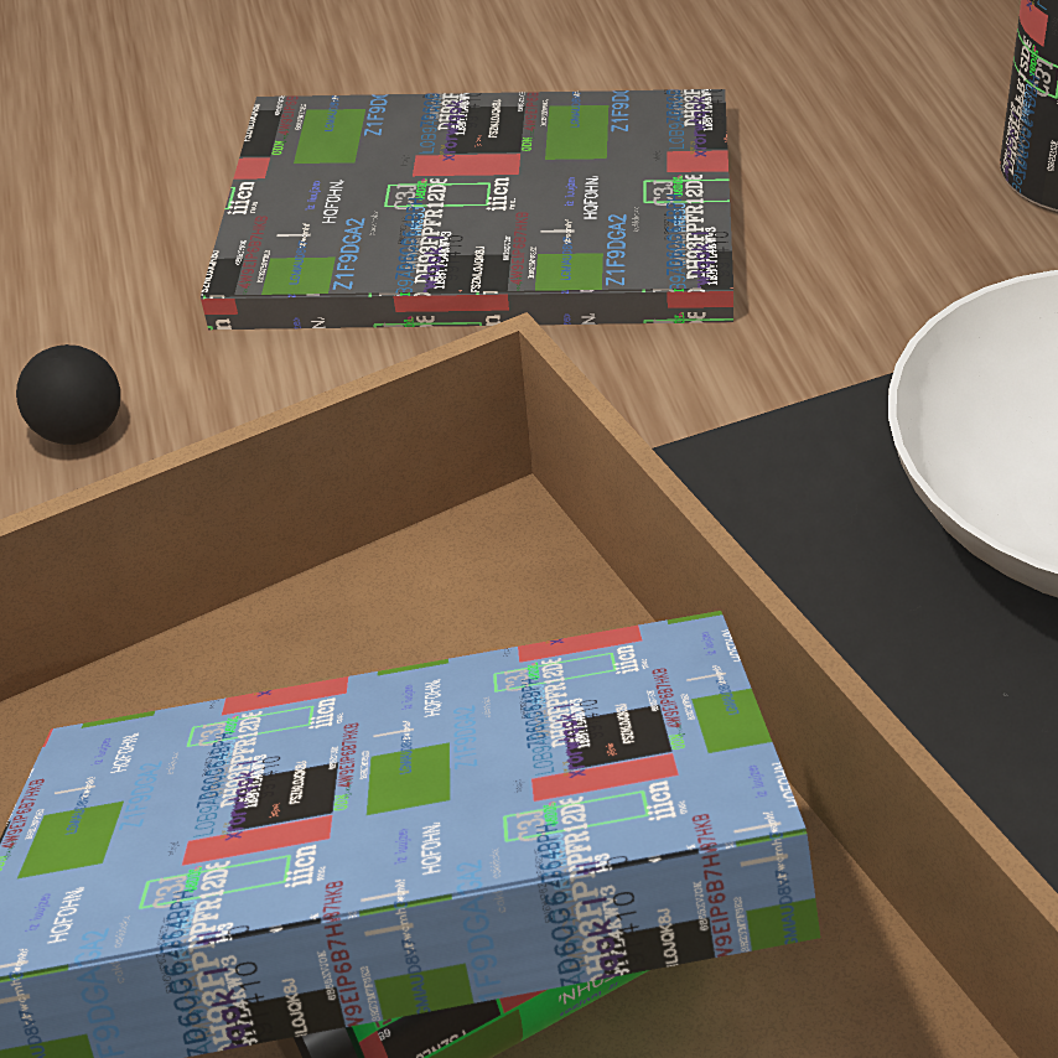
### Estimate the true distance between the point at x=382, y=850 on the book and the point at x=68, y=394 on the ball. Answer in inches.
13.4 inches

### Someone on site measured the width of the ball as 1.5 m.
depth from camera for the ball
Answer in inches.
28.2 inches

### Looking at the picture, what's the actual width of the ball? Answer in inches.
Roughly 1.5 inches. The 1.5 m figure must have the wrong number or unit.

